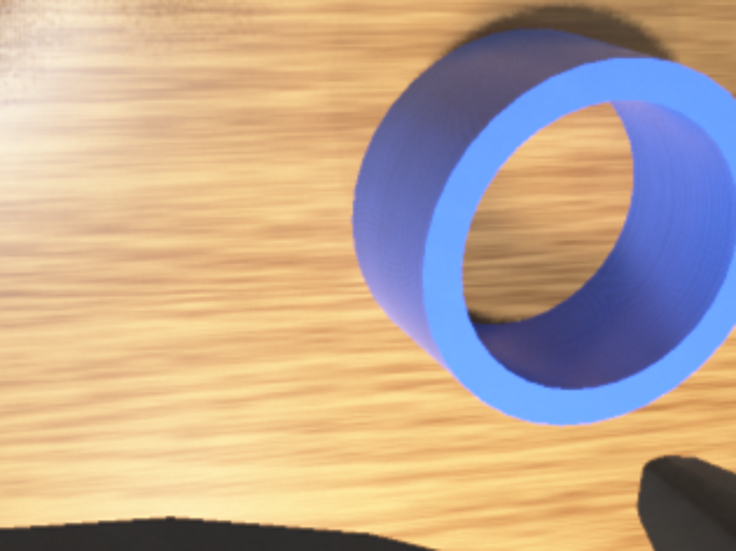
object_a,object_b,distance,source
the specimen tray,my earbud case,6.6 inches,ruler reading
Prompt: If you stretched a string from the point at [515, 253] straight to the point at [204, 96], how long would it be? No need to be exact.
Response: 4 inches

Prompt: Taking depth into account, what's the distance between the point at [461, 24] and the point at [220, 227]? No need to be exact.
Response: 3 inches

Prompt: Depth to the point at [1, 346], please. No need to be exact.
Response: 13 inches

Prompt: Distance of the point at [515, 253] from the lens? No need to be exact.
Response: 15 inches

